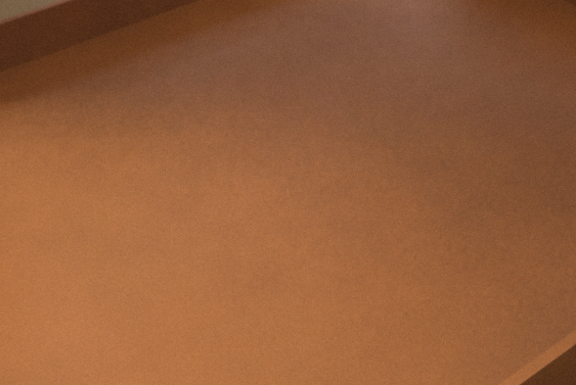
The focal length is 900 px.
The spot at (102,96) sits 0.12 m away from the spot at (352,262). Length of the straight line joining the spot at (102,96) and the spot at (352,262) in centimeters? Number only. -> 12
